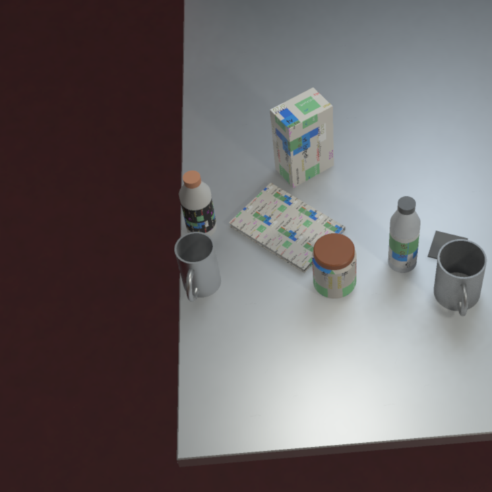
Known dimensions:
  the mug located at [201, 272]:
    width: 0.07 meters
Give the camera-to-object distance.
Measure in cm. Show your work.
Real span = 7.0 cm (your figure)
Endpoints: (179, 270), (217, 260)
Span in pixels = √((217 - 179)² + (270 - 260)²) = 39 px
Focal length ≈ 950 px
Depth = focal length · real span / span in pixels = 950 · 7.0 / 39 = 170.5 cm
